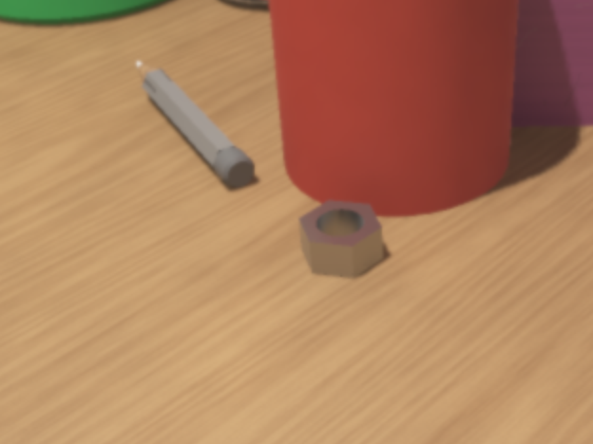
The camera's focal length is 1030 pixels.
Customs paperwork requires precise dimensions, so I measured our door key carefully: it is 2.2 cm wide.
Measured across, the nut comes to 2.1 cm.
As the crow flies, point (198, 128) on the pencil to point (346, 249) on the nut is 7.8 cm.
